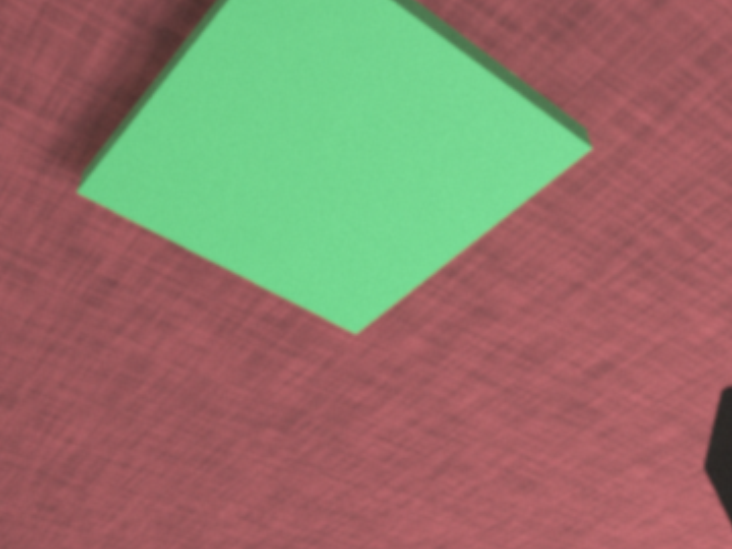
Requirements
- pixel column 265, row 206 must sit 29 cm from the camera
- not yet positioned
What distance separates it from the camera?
22.3 cm.

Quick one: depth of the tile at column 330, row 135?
20.7 cm.

